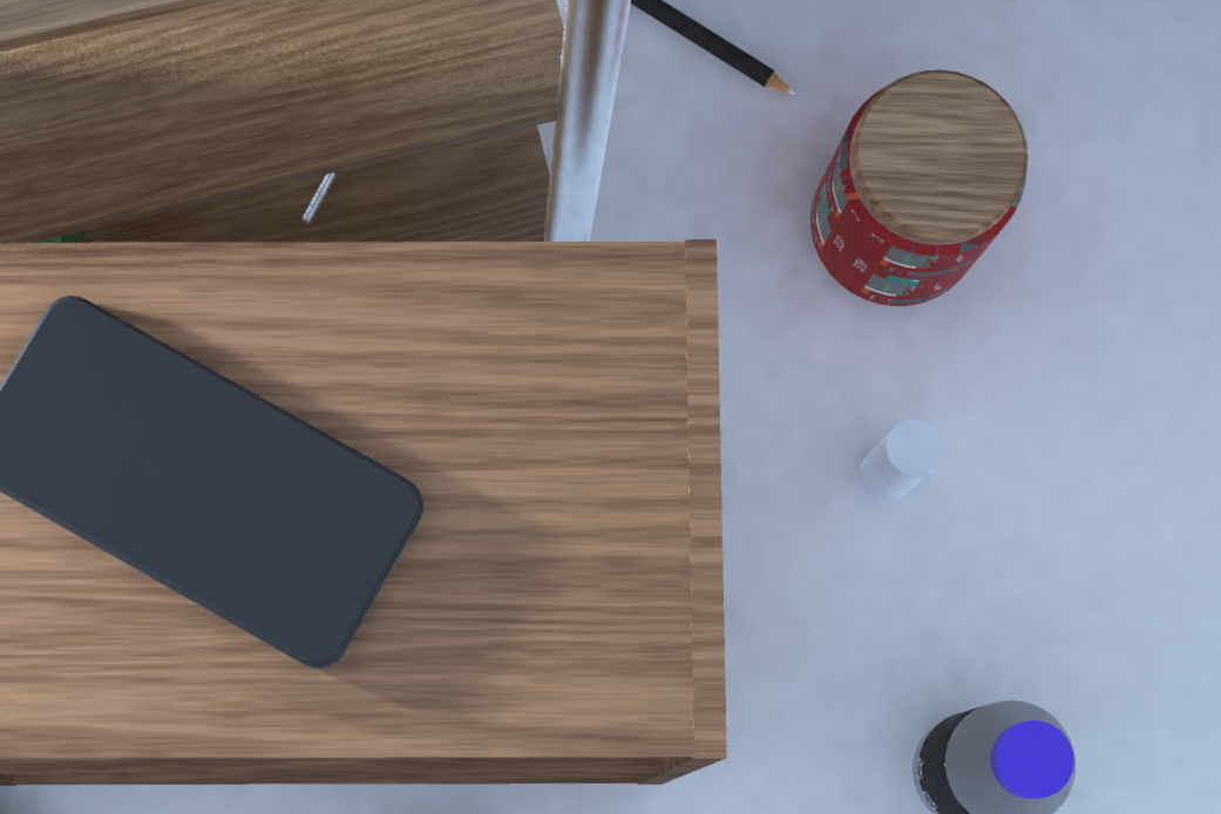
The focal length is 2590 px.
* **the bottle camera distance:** 1.008 m
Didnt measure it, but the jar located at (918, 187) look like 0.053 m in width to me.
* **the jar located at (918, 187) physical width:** 0.075 m
